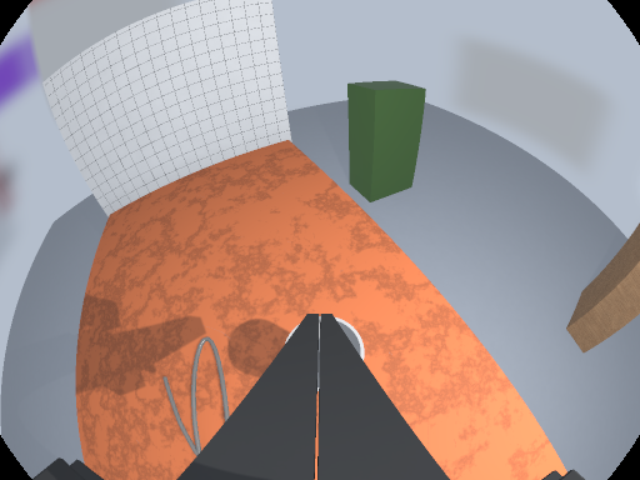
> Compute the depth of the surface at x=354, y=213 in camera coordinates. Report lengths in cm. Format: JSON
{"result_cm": 45.2}
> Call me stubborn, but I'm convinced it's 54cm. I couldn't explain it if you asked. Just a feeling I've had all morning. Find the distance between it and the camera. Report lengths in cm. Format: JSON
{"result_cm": 45.2}
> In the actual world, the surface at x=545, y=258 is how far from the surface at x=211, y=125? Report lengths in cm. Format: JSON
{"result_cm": 244}
